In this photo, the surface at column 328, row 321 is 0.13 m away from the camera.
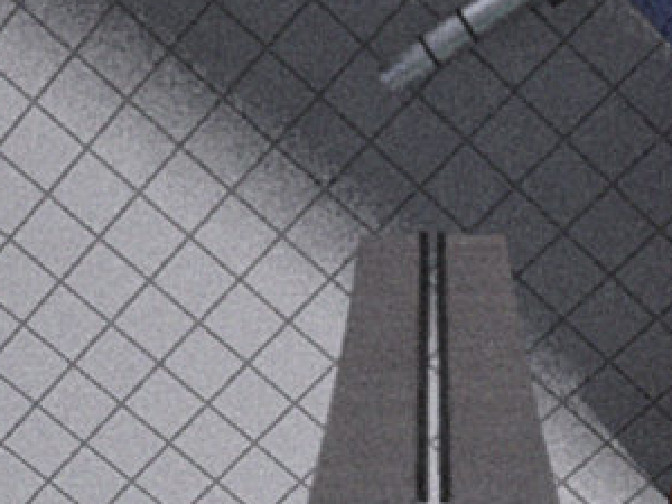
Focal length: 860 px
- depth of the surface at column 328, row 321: 0.13 m
